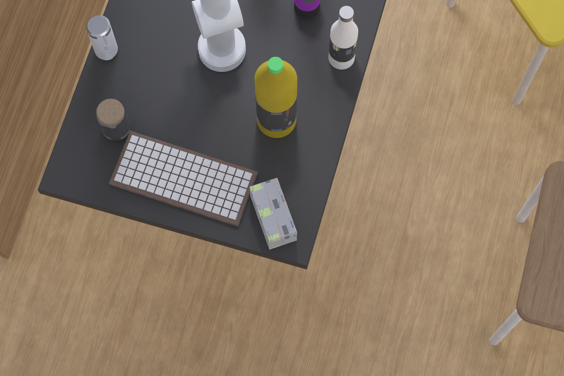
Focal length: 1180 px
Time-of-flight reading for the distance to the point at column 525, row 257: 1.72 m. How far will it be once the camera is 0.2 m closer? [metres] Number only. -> 1.52
